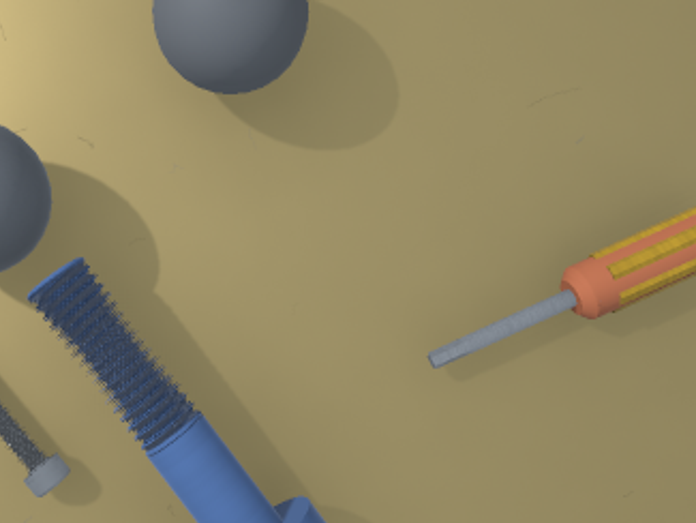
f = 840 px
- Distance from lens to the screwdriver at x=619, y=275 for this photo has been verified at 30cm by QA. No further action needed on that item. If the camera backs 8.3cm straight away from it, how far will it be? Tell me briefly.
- That comes to 38.3cm.
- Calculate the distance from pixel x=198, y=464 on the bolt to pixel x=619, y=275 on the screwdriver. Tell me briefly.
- Straight-line distance, pixel x=198, y=464 on the bolt to pixel x=619, y=275 on the screwdriver: 15.6cm.
